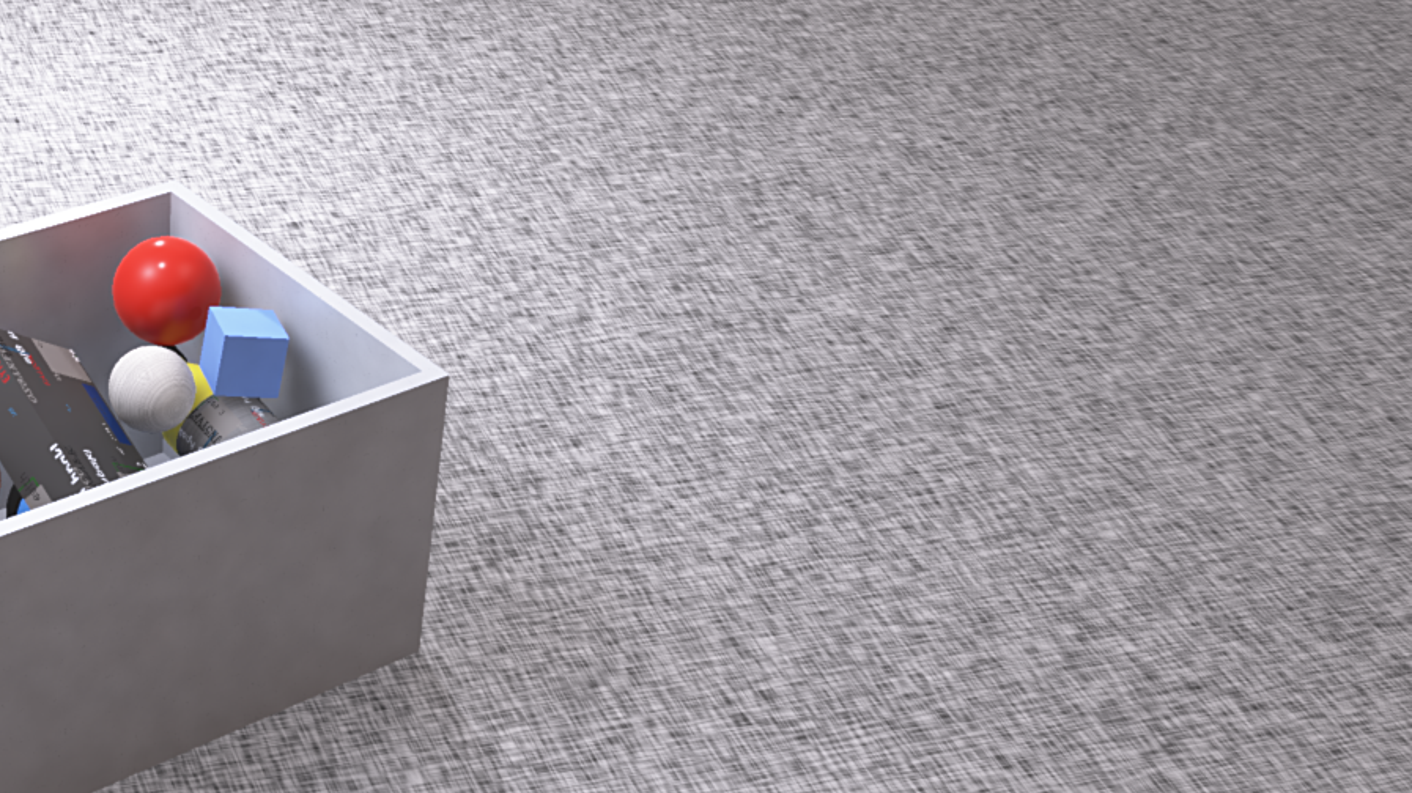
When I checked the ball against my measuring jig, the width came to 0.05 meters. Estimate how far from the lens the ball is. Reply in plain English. The scene depth at the ball is 1.48 meters.
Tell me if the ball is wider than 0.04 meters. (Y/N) Y
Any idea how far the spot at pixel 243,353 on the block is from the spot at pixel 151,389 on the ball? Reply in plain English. The straight-line distance between the spot at pixel 243,353 on the block and the spot at pixel 151,389 on the ball is 0.06 meters.
